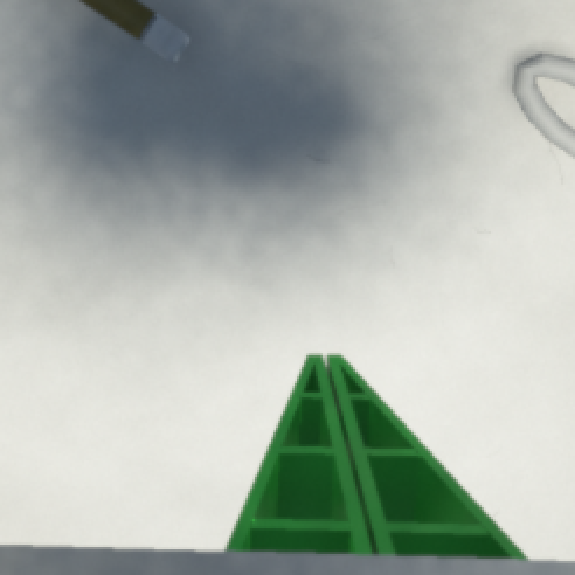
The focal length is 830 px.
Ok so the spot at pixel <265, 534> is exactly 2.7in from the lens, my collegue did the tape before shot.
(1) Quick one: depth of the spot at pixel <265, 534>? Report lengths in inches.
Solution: 2.7in
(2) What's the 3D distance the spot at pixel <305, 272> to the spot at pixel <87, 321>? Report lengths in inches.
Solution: approximately 1.7in
